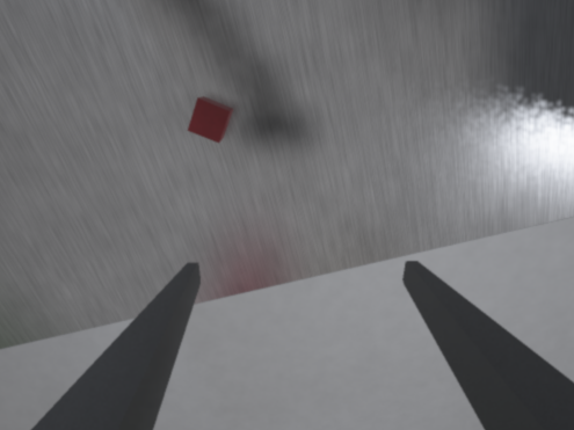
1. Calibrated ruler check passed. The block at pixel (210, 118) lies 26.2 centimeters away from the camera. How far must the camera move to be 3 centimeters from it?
23.2 centimeters
